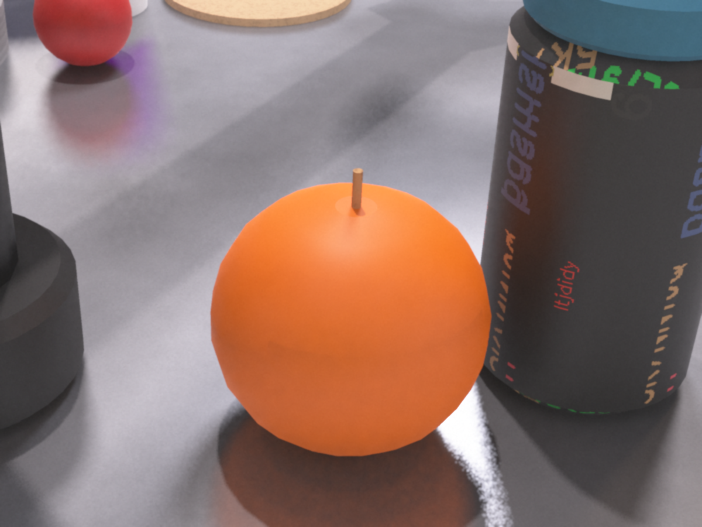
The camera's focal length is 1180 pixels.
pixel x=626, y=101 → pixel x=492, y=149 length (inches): 7.7
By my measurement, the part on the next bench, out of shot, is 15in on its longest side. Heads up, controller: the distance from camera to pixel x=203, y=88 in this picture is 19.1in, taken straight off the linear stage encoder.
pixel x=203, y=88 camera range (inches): 19.1
